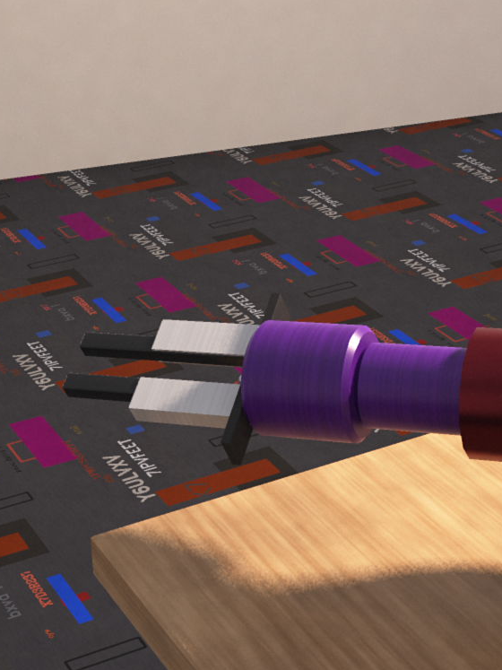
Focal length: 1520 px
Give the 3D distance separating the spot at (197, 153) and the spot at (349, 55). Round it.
42 cm
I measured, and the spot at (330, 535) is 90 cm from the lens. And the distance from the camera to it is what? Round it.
90 cm
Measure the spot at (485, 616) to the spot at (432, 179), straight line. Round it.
260 cm
